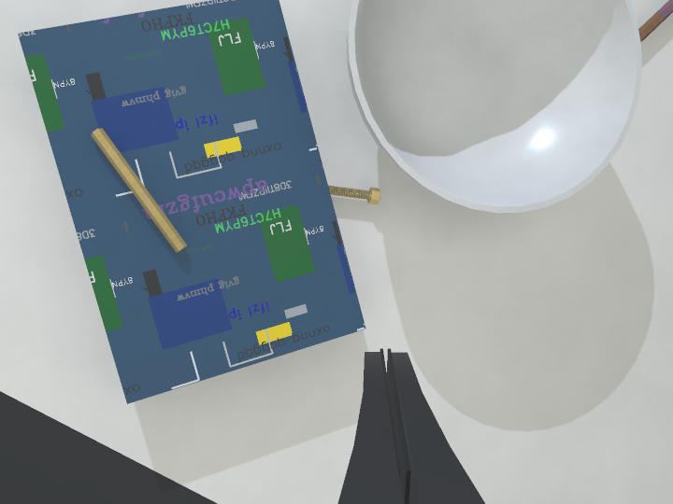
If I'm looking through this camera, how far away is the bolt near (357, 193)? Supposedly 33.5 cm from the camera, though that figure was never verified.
I'd say 29.5 cm.
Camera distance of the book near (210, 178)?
Close to 26.3 cm.
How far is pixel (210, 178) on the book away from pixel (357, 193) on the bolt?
I'd say 7.7 cm.
